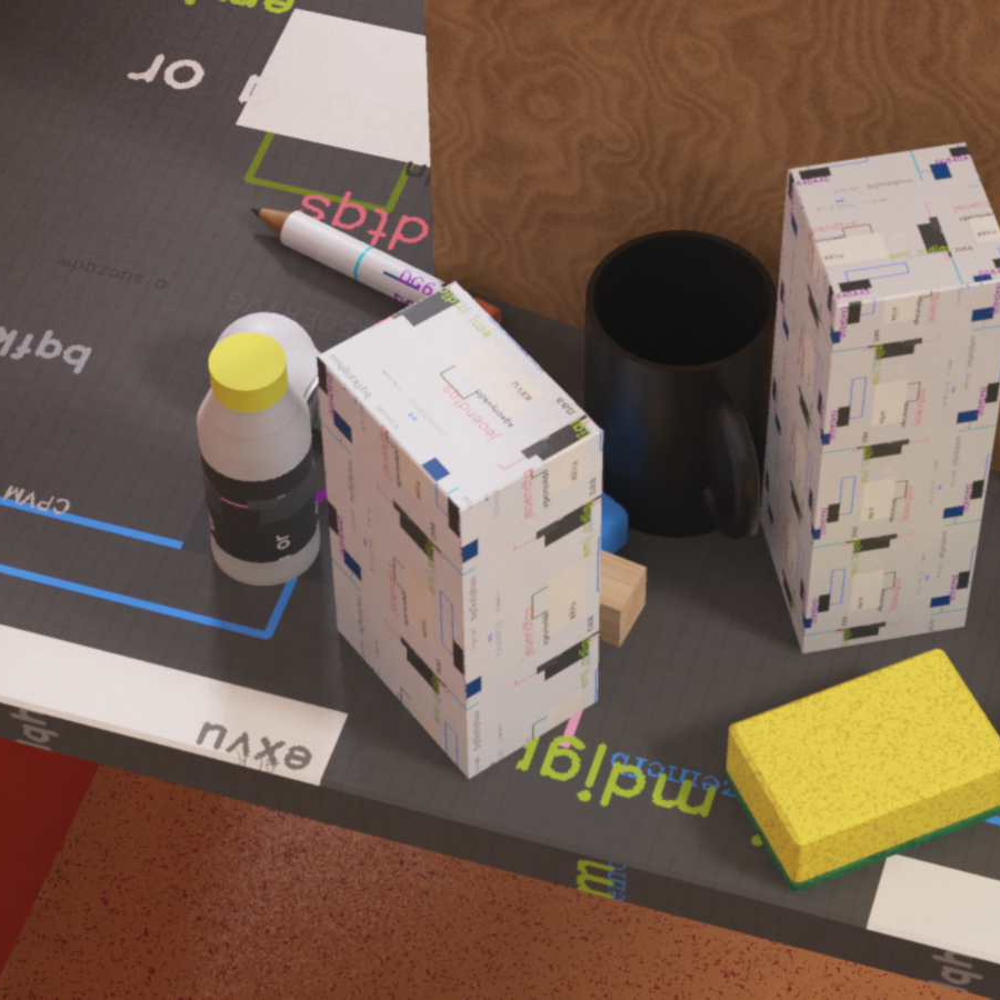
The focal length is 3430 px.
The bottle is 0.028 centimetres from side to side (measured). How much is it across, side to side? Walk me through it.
0.028 centimetres can't be right, so I'll go by the picture.
Distance ≈ 135.2 cm
Edge pixels: (201, 464), (312, 453)
Size in the image = √((312 - 201)² + (464 - 453)²) = 112 px
Real size = distance × size in the image / focal length = 135.2 × 112 / 3430 = 4.4 cm
